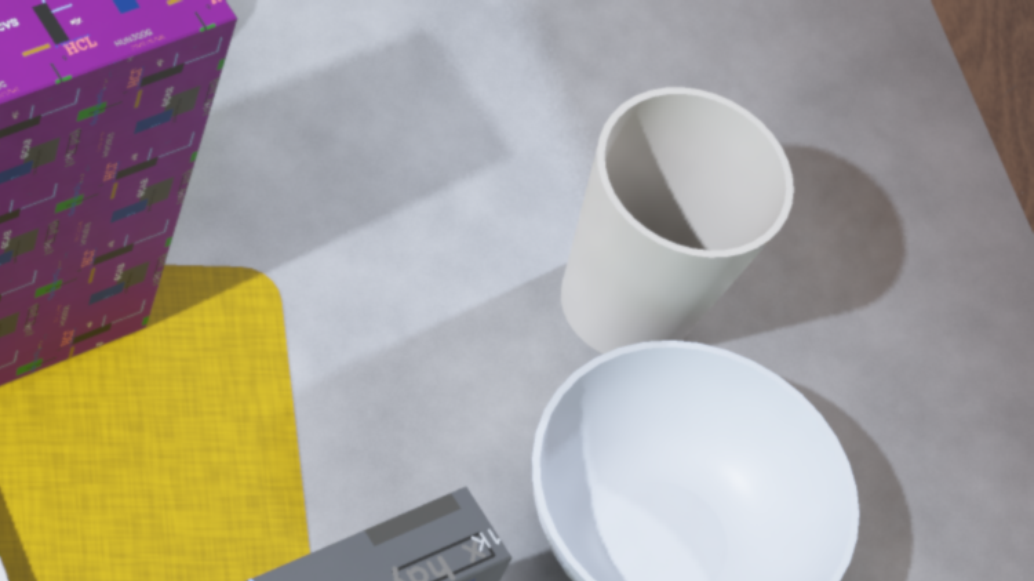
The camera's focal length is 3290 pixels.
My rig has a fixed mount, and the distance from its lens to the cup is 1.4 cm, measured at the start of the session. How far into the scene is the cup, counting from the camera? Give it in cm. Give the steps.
1.4 cm can't be right, so I'll go by the picture.
Physical span: about 10.5 cm
Opposite edges: (651, 341), (715, 94)
Span in the image = sqrt((715 - 651)^2 + (341 - 94)^2) = 255 px
Depth = focal length * physical span / span in the image = 3290 * 10.5 / 255 = 135.5 cm
